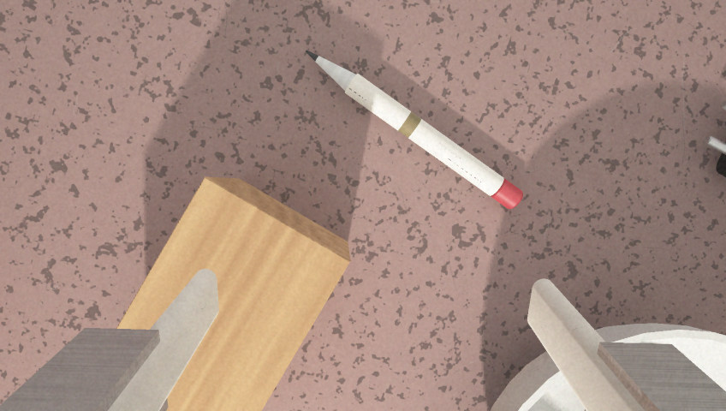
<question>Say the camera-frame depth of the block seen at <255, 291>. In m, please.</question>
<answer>Around 0.158 metres.</answer>
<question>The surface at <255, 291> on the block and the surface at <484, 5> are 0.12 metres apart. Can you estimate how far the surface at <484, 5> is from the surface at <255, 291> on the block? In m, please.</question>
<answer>0.12 metres.</answer>
